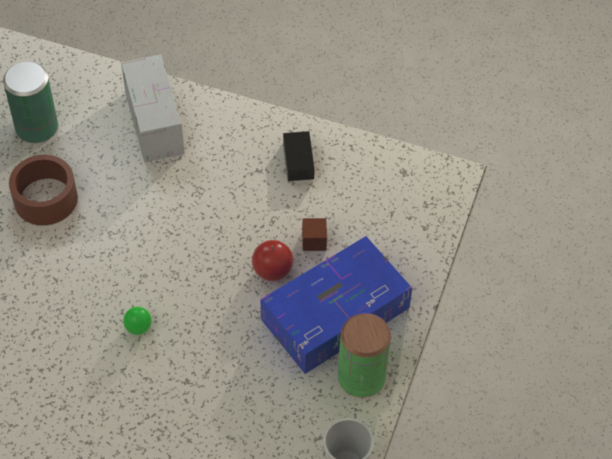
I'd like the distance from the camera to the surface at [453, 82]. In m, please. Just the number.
3.22
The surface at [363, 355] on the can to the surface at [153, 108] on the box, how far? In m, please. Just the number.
0.54
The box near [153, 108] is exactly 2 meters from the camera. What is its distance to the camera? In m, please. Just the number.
2
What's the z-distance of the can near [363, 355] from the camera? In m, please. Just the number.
1.73
